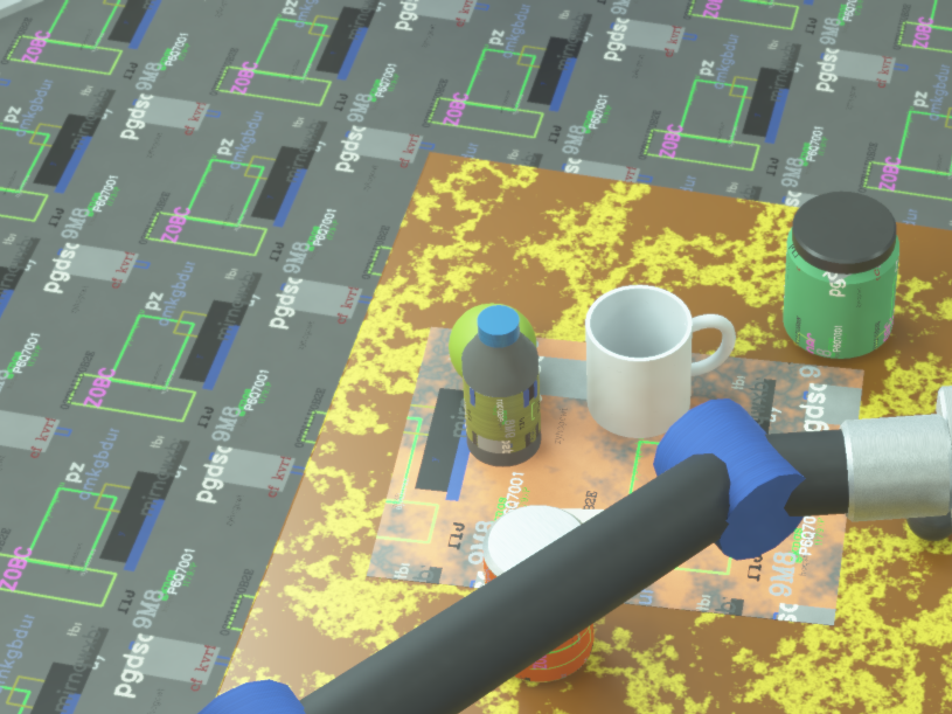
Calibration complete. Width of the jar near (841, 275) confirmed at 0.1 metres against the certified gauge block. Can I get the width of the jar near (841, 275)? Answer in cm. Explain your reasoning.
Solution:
Real size = 10.0 cm (given)
Answer: 10.0 cm
